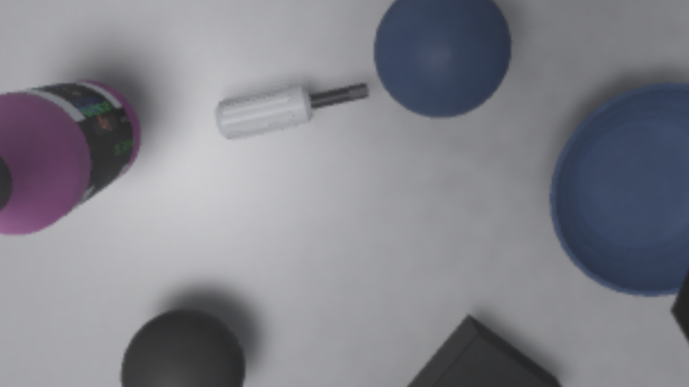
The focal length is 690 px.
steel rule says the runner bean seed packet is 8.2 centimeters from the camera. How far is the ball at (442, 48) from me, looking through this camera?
about 31 centimeters
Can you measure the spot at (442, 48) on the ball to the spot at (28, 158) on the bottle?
about 18 centimeters
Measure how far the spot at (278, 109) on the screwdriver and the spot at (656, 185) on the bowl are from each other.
about 21.3 centimeters
